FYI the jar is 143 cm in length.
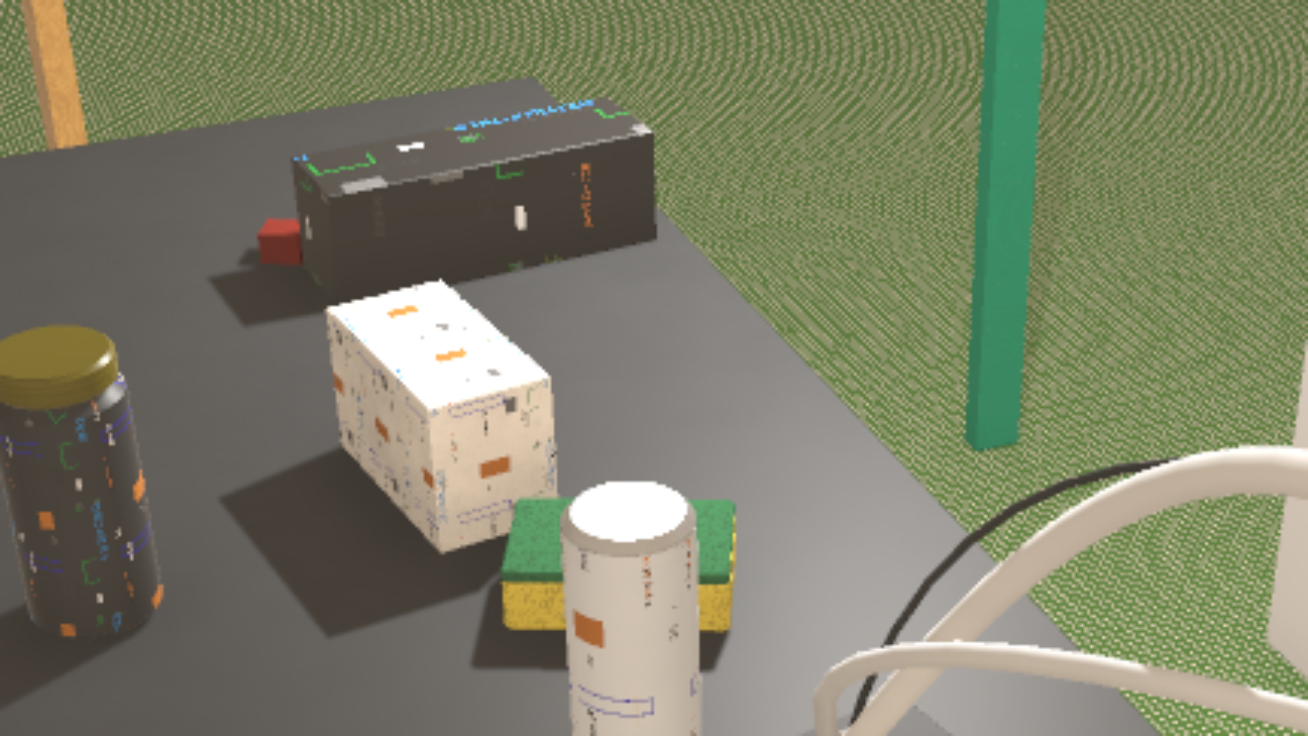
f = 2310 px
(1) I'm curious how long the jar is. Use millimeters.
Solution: I think there's been a mix-up: it looks like 143 mm, not 143 cm.
